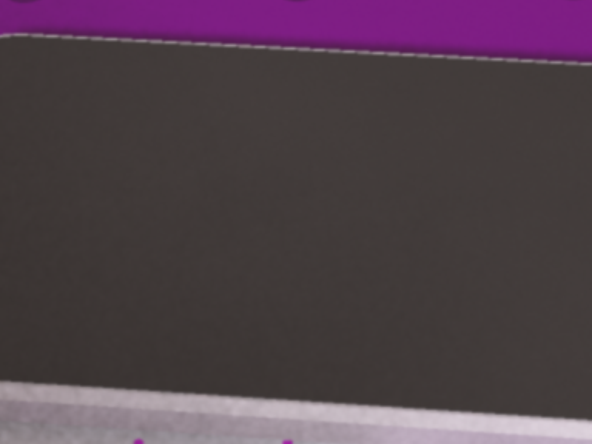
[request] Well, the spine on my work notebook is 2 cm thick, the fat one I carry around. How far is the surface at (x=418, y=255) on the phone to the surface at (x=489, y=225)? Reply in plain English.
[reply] The 3D distance between the surface at (x=418, y=255) on the phone and the surface at (x=489, y=225) comes to 1 cm.
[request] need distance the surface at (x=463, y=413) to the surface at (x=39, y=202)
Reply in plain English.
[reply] The distance from the surface at (x=463, y=413) to the surface at (x=39, y=202) is 7 cm.
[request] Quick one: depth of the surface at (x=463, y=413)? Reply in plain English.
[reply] Along the camera's viewing axis, the surface at (x=463, y=413) is 32 cm out.
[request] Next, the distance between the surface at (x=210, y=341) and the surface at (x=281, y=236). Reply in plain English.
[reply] The 3D distance between the surface at (x=210, y=341) and the surface at (x=281, y=236) comes to 2 cm.
